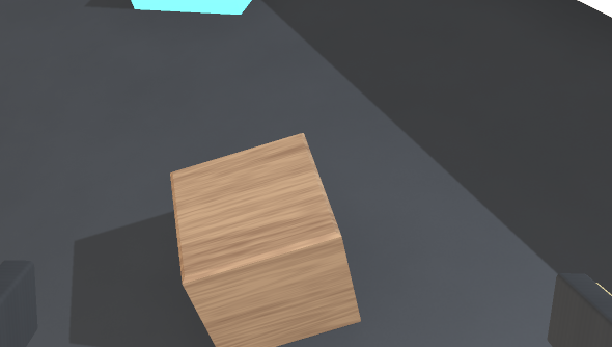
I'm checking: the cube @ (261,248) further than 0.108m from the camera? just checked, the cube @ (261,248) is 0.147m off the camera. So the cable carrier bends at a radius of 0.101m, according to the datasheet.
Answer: yes
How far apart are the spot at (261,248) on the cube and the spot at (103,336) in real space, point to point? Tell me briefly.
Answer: 0.067m
